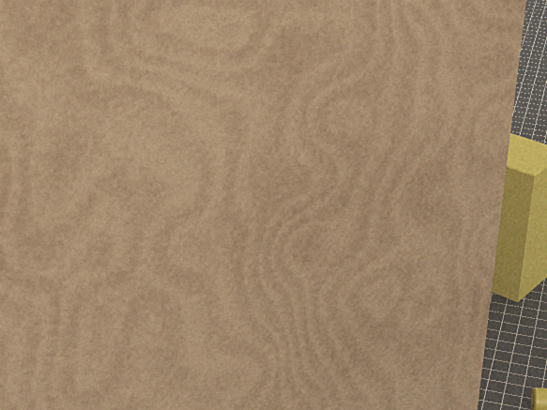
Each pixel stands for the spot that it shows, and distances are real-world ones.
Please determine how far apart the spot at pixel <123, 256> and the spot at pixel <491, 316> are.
approx. 36.6 centimetres
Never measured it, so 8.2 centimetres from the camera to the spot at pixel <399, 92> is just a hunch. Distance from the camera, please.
approx. 47.6 centimetres
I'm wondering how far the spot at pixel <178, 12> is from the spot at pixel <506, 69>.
approx. 15.9 centimetres
